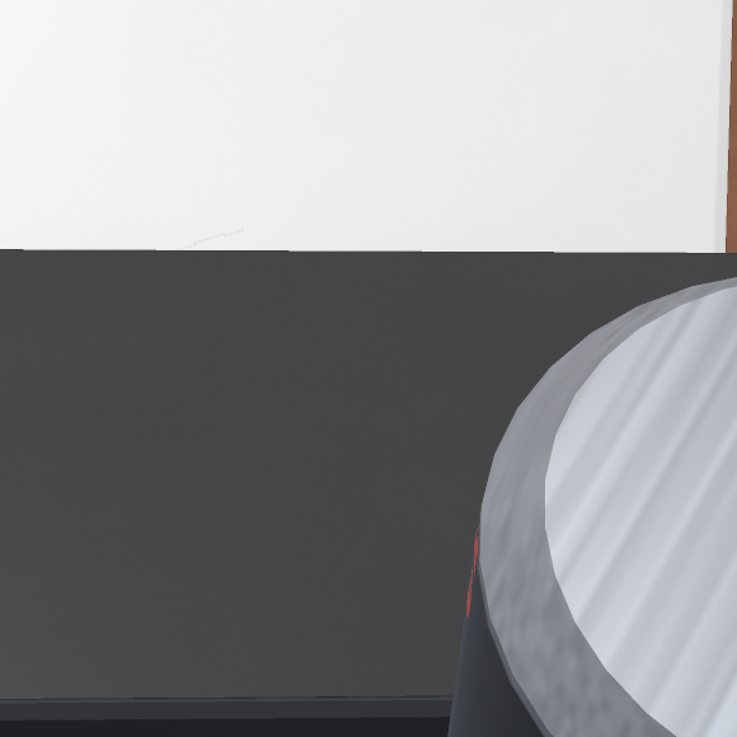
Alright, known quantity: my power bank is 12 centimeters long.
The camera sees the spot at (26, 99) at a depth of 38 centimeters.
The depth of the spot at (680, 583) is 16 centimeters.
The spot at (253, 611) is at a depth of 31 centimeters.
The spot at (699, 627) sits 16 centimeters from the camera.
